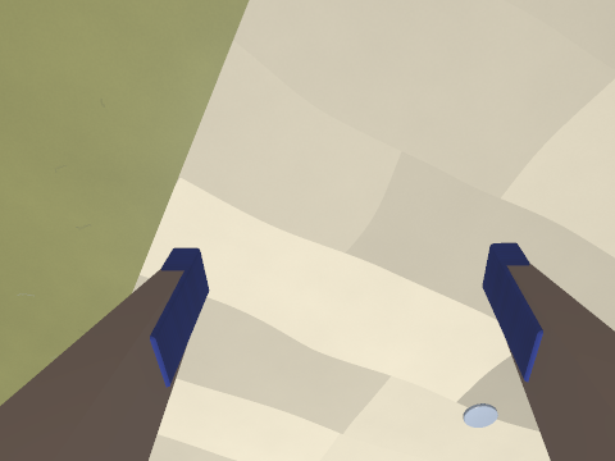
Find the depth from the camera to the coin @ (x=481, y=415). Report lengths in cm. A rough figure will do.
23

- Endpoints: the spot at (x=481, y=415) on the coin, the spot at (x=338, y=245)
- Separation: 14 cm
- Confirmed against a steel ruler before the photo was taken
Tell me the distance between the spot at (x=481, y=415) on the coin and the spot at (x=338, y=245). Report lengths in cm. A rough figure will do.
14

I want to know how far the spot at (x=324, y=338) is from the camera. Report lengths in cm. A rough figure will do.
21

